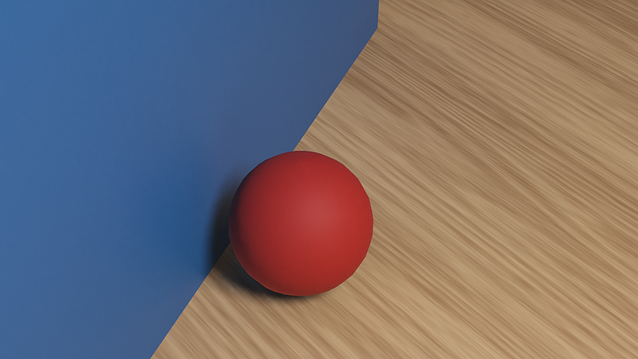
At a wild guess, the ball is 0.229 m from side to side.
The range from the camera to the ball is 0.447 m.
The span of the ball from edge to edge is 0.048 m.
